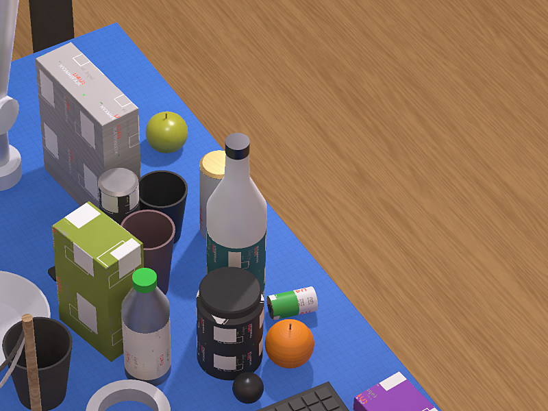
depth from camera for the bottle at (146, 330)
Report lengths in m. 2.51 m
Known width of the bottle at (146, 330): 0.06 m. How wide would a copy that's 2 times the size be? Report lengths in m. 0.12 m
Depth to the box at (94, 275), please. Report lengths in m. 2.62 m
